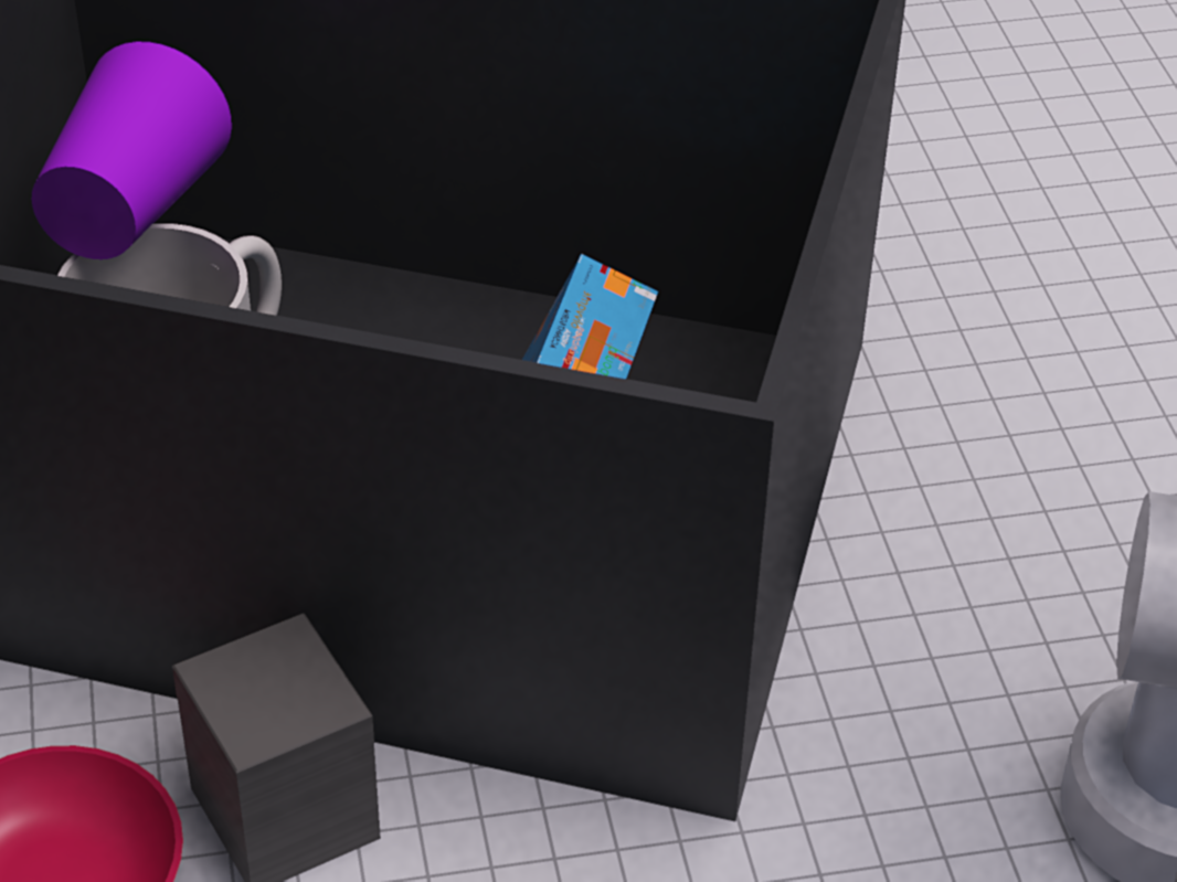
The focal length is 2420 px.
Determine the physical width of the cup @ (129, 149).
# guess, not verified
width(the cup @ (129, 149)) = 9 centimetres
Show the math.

Depth ≈ 106.9 cm
Edge pixels: (77, 103), (174, 200)
Apparent span = sqrt((174 - 77)^2 + (200 - 103)^2) = 137 px
Real span = depth * apparent span / focal length = 106.9 * 137 / 2420 = 6.1 cm
